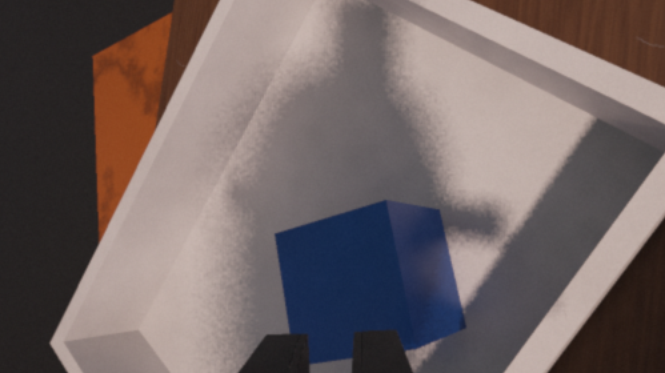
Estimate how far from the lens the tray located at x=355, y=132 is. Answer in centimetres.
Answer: 22.4
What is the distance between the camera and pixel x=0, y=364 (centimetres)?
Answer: 185.9
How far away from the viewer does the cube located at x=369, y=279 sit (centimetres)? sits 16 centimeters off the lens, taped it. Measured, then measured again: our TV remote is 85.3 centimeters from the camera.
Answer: 16
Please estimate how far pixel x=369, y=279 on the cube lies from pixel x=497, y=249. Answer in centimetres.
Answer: 5.6
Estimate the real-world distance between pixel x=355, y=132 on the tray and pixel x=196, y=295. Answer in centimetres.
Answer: 12.3
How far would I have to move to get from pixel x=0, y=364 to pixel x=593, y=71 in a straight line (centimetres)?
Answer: 222.8
